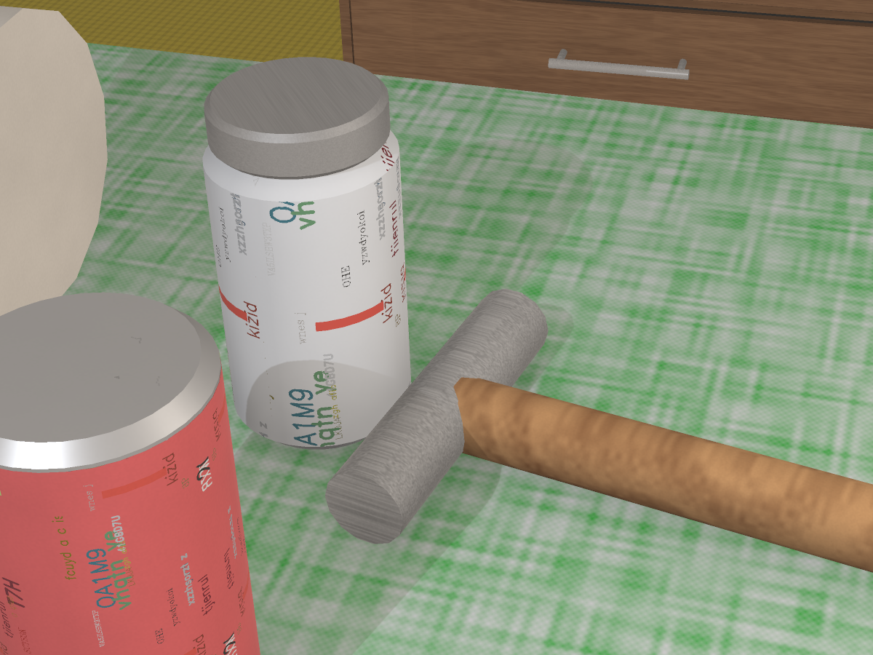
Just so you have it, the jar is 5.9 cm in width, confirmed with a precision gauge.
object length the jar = 12.6 cm.
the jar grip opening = 5.9 cm.
